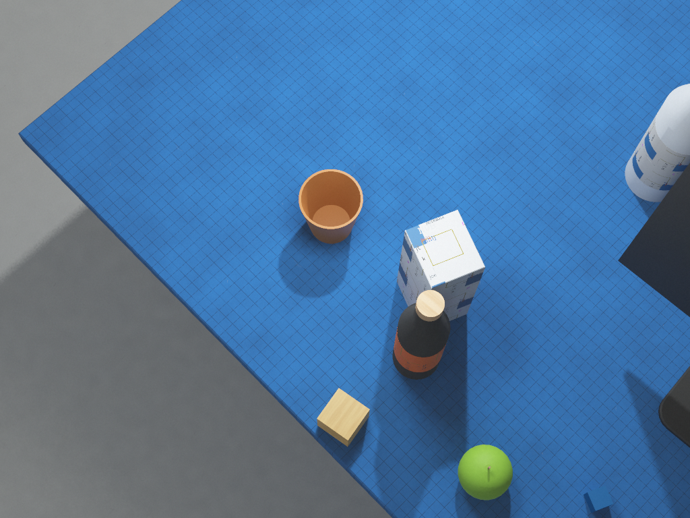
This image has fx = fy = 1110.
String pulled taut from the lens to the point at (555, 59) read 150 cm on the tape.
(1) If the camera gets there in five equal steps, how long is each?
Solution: 30 cm
